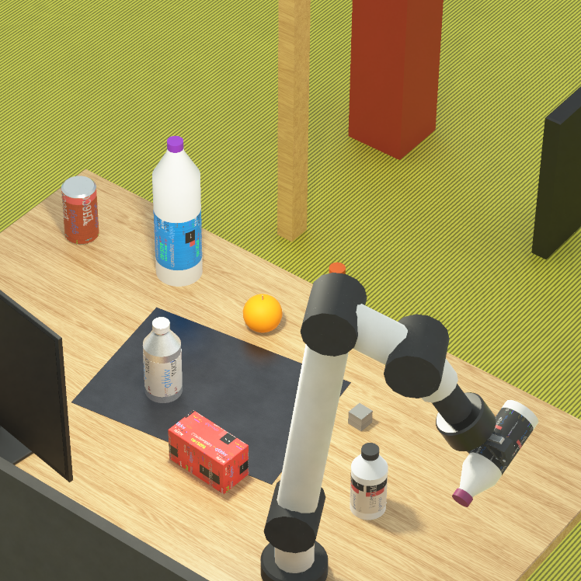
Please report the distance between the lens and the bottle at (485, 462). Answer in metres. 3.54 metres.
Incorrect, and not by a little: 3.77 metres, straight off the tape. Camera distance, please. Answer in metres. That's 3.77 metres.
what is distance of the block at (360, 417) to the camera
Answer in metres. 4.33 metres.
